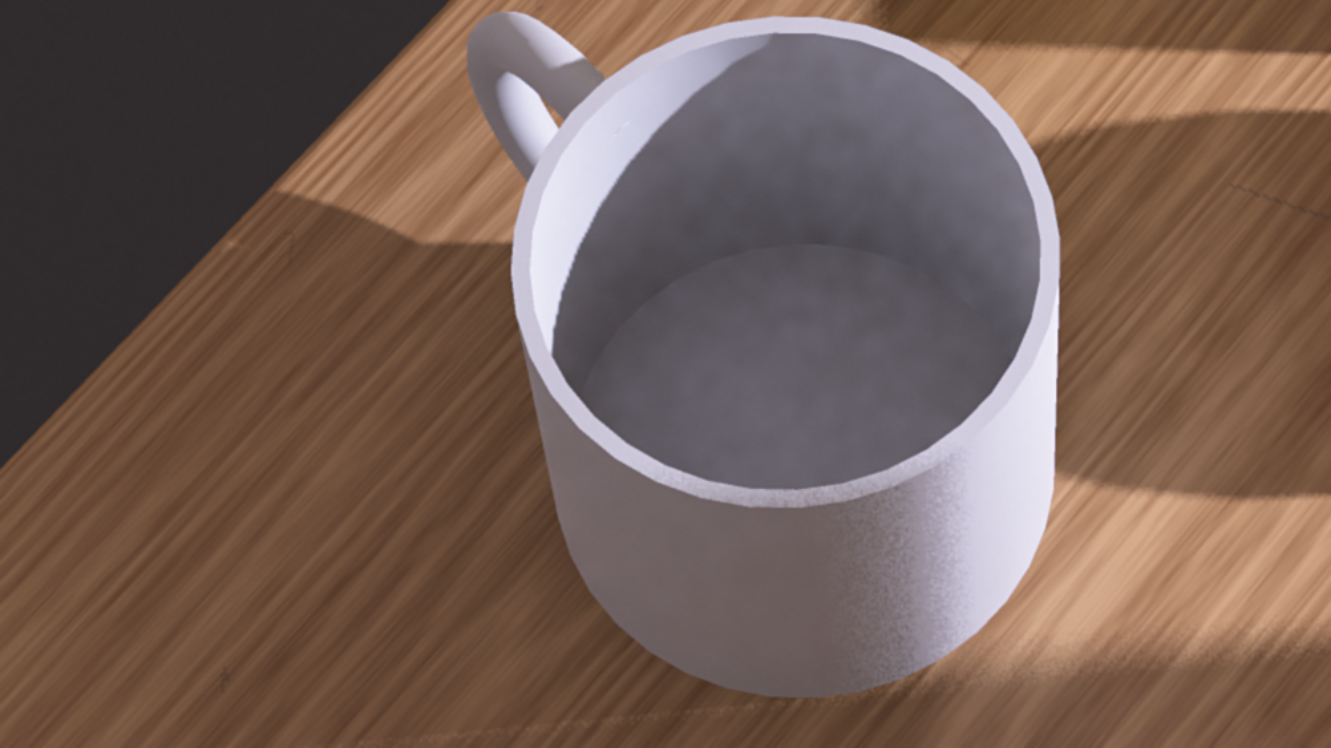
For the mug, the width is 85 mm.
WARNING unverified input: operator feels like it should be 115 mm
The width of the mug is 85 mm.
